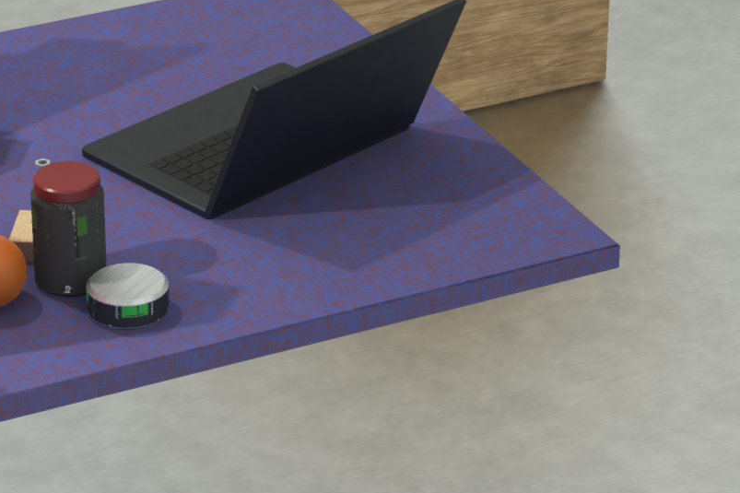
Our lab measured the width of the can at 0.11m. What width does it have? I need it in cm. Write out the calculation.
Physical size = 11.0 cm (as stated)
So the width is 11.0 cm.
